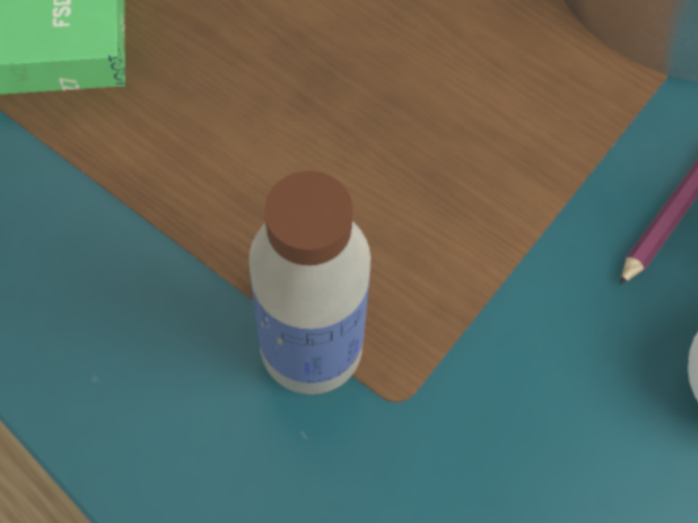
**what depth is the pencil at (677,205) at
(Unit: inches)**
20.7 inches

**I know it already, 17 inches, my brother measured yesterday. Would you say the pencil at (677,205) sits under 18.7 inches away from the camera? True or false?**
True

